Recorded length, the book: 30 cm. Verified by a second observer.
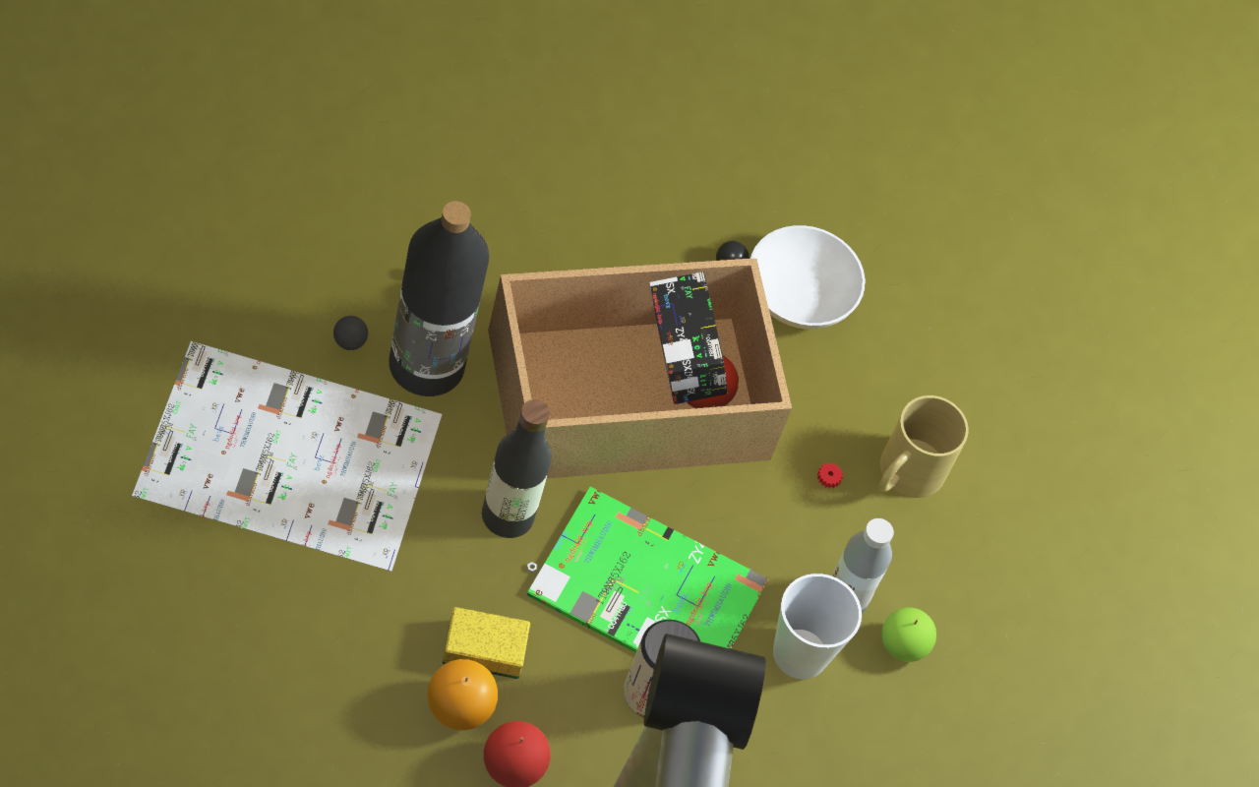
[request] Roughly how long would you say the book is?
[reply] 30 cm
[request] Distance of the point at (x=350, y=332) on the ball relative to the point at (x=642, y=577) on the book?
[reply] Around 58 cm
